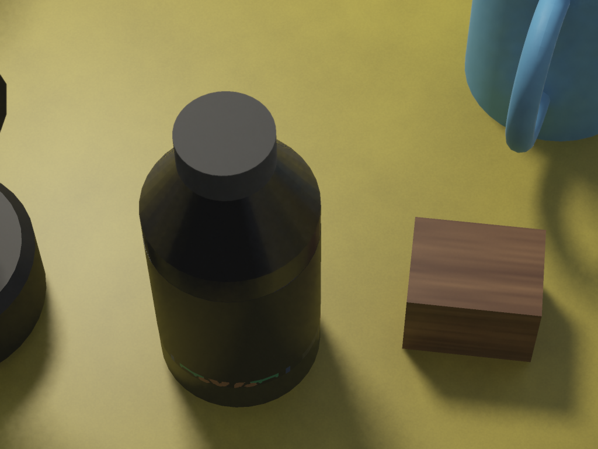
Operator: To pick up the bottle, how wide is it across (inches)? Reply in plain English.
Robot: It's about 2.2 in across.
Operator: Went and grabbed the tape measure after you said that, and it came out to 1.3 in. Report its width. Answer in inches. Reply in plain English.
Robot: 1.3 in, going by the figure you gave.
